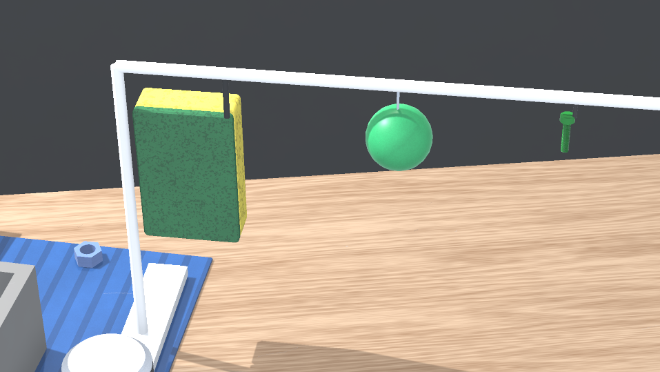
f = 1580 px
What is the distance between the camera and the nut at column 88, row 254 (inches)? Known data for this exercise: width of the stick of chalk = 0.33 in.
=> 47.5
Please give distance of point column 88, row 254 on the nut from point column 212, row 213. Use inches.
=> 7.3
